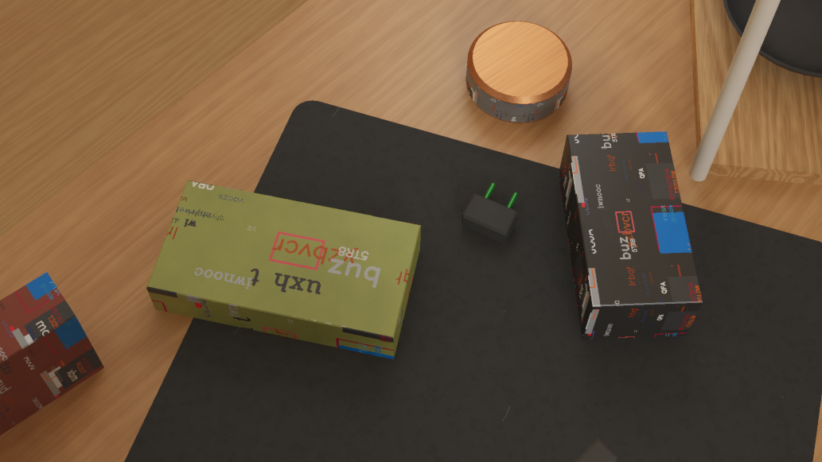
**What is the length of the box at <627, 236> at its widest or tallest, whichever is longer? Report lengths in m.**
0.149 m

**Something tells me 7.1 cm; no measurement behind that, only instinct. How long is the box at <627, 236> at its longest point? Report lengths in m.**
0.149 m

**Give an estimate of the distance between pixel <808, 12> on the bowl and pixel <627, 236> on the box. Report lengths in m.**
0.303 m

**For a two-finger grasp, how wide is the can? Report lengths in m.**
0.083 m

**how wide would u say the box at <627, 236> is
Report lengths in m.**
0.085 m

